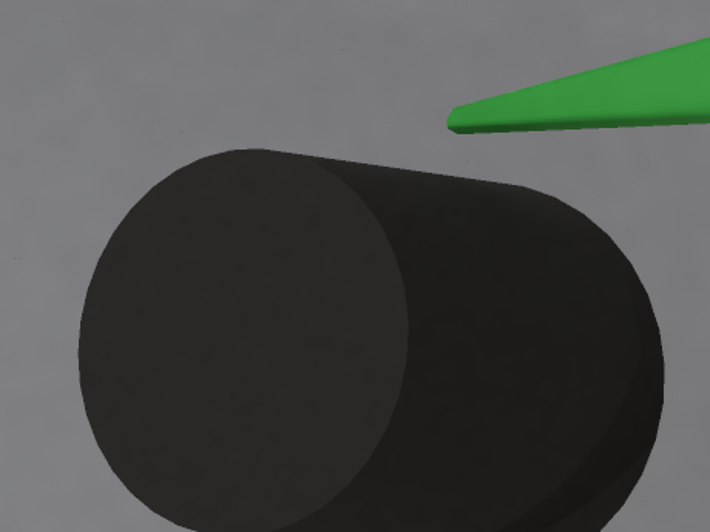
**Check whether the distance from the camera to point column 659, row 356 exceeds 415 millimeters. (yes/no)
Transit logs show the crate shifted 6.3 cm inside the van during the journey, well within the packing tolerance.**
No

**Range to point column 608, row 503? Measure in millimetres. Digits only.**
275

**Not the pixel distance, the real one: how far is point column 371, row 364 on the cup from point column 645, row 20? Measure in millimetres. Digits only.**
1681

